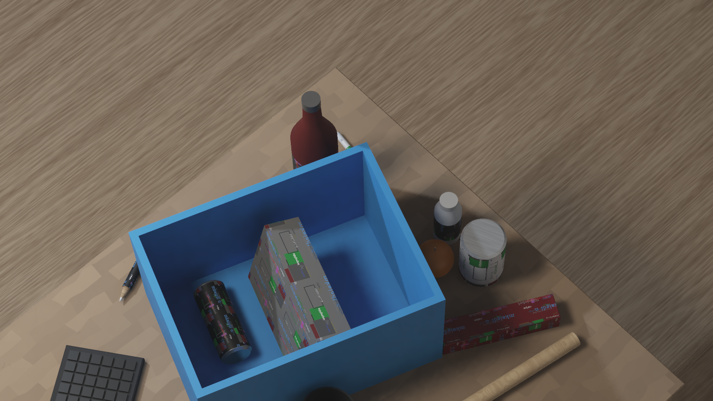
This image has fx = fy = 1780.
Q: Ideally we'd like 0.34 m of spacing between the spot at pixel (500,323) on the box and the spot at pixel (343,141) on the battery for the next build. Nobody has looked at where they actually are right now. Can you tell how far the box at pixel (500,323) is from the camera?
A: About 2.86 m
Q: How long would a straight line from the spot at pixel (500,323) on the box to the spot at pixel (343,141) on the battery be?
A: About 0.44 m
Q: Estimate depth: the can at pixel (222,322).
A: About 2.85 m
